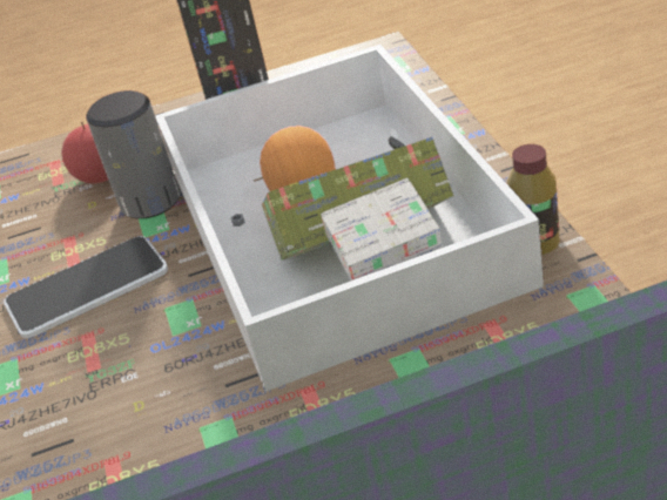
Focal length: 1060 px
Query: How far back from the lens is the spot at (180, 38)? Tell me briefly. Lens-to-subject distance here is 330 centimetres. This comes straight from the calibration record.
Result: That's 330 centimetres.
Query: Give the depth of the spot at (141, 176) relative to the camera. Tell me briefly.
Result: That's 114.6 centimetres.
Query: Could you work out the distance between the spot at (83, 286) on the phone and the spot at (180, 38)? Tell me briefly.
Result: I get 232.5 centimetres.
